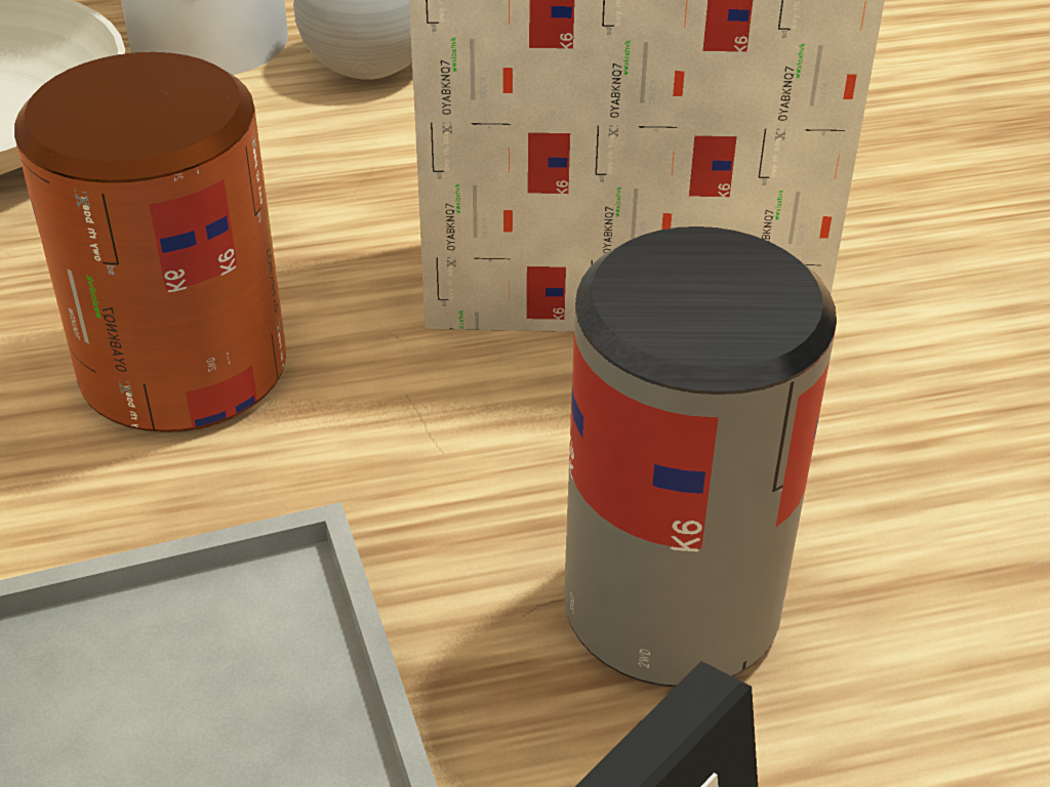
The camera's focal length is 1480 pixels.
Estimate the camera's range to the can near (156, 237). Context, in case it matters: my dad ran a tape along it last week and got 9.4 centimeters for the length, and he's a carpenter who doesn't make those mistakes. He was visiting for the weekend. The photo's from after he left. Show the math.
Actual size = 9.4 cm, as given
Opposite edges: (117, 55), (212, 425)
Apparent size = √((212 - 117)² + (425 - 55)²) = 382 px
Distance = focal length × actual size / apparent size = 1480 × 9.4 / 382 = 36.4 cm
